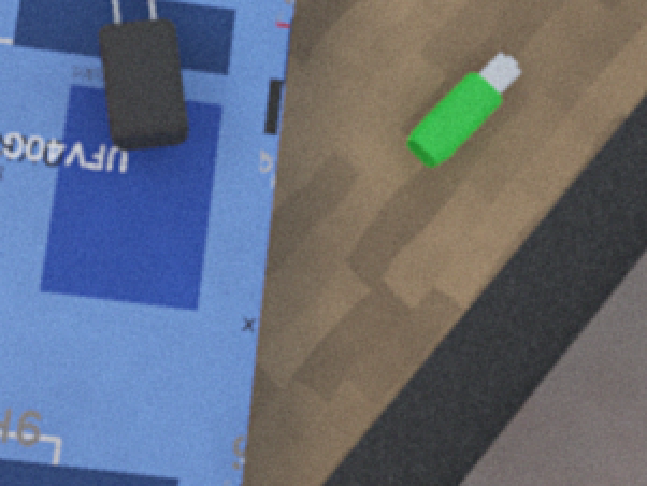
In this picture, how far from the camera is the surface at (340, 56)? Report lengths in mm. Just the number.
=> 288
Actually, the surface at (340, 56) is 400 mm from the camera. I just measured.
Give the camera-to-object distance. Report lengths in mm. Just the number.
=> 400
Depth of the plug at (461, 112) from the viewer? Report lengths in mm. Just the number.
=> 392
